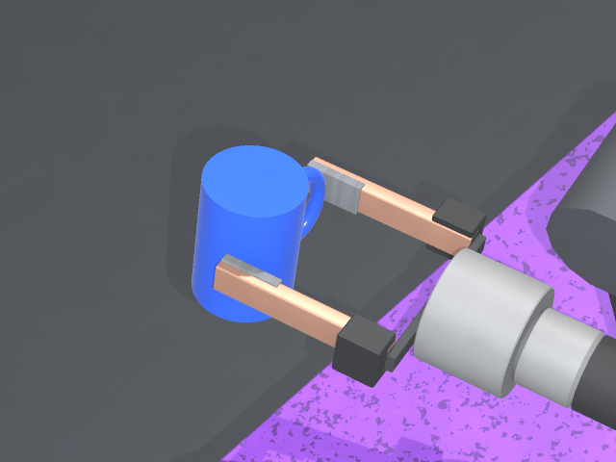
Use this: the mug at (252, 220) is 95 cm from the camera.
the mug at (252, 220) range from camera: 95 cm.
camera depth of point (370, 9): 209 cm.
